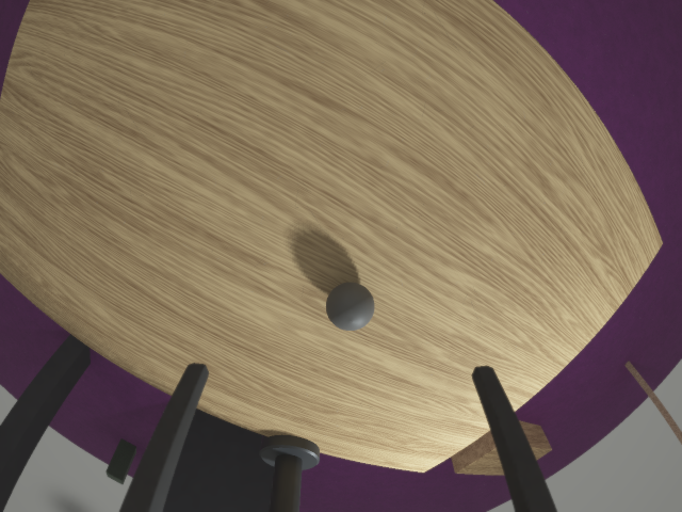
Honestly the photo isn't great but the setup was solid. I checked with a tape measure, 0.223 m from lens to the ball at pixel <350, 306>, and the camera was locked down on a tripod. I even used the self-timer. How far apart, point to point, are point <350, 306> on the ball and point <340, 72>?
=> 0.17 m
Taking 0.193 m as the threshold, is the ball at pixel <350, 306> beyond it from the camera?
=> Yes
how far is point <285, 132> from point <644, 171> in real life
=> Straight line: 1.767 m.
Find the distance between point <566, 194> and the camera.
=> That's 0.219 m.
